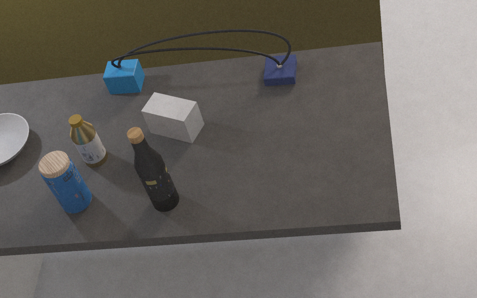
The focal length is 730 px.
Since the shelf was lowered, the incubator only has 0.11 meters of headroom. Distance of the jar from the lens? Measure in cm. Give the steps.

Physical size ≈ 7.1 cm
Edges: (51, 191), (79, 172)
Size in pixels = √((79 − 51)² + (191 − 172)²) = 34 px
Distance from the camera = focal length × physical size ÷ size in pixels = 730 × 7.1 ÷ 34 = 152.4 cm
